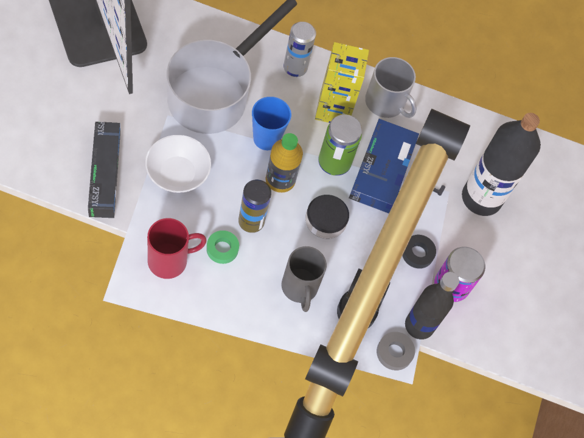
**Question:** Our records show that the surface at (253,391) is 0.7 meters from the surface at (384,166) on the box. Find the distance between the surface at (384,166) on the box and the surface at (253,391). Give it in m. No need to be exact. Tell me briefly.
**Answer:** 0.7 meters

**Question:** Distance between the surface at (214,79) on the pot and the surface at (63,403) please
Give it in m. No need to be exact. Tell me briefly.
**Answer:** 0.8 meters

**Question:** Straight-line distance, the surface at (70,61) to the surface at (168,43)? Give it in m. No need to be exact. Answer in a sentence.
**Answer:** It comes to 0.2 meters.

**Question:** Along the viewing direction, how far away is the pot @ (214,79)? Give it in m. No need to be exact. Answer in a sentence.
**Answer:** That's 2 meters.

